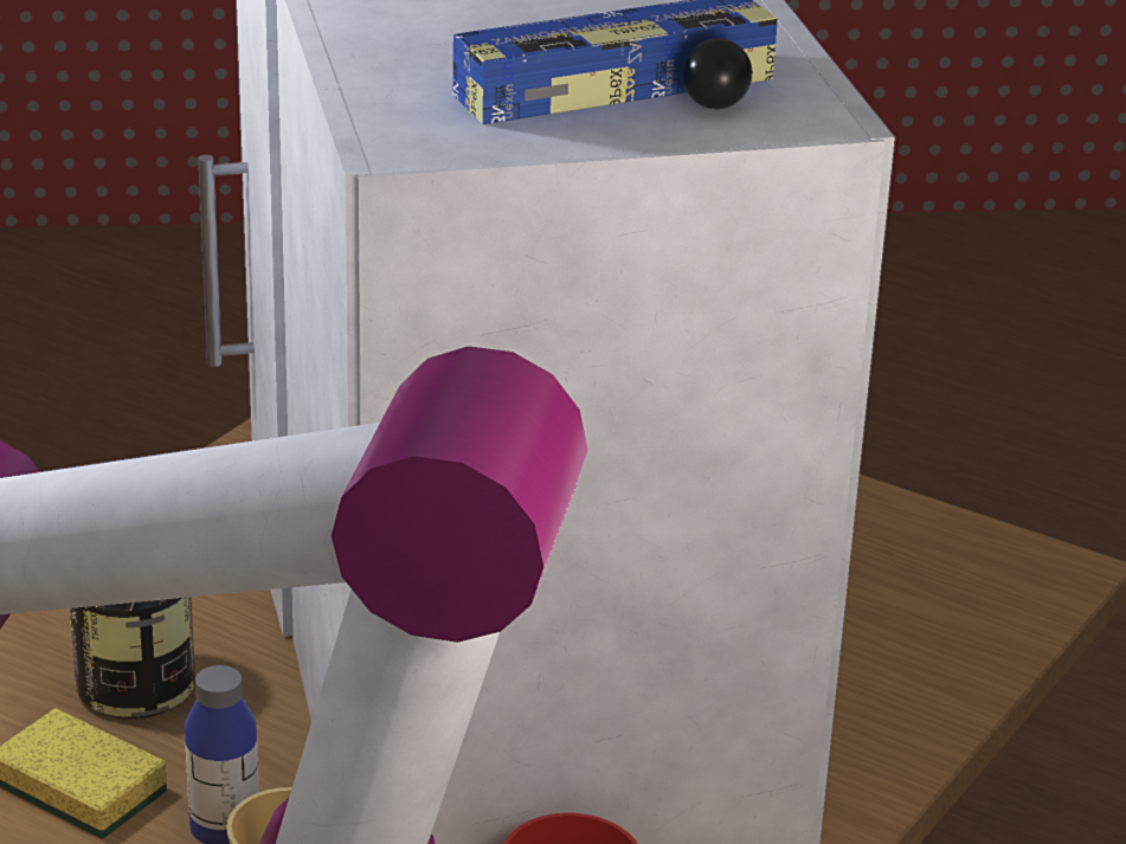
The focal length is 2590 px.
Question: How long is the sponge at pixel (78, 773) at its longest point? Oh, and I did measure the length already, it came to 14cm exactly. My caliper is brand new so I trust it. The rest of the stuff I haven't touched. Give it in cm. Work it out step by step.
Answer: Real size = 14.0 cm, as given
There's nothing to calculate: the length is 14.0 cm.
